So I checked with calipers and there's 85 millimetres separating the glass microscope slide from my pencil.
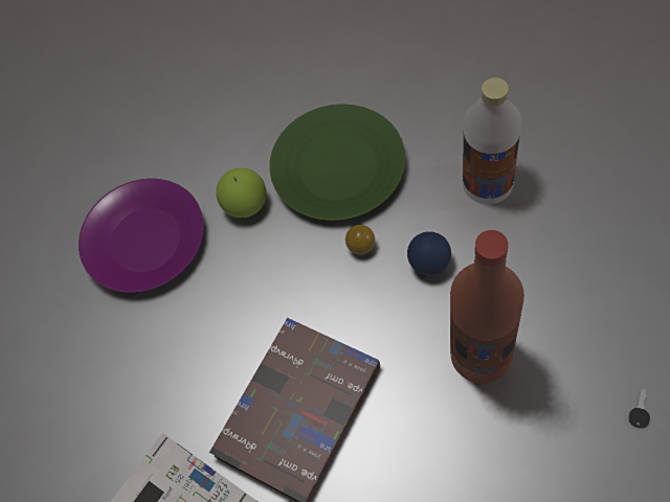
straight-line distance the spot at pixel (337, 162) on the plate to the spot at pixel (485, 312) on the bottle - 416 millimetres.
